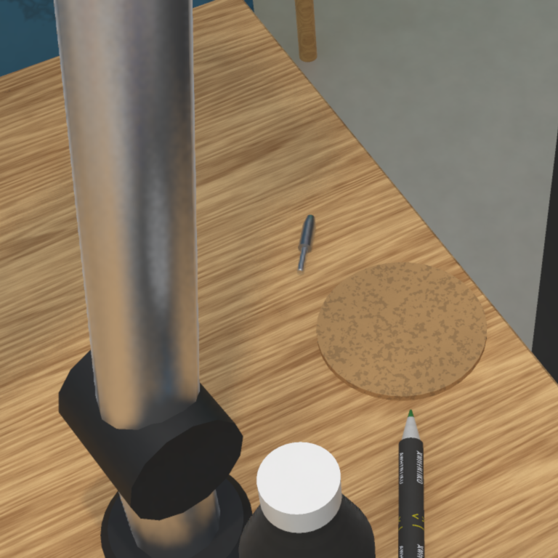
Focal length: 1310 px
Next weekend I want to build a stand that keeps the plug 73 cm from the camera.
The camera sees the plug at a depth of 76 cm.
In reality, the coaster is 9 cm wide.
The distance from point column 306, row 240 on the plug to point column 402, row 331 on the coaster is 8 cm.
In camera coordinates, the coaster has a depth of 72 cm.
